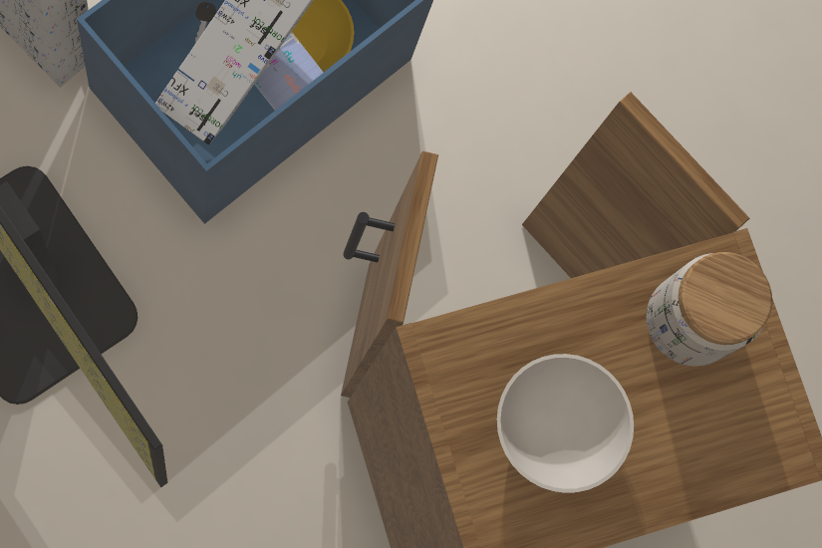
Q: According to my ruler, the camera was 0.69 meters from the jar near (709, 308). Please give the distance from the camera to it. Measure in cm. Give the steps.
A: Depth ~ 69.0 cm (given)
No estimate is needed, so the answer is 69.0 cm.
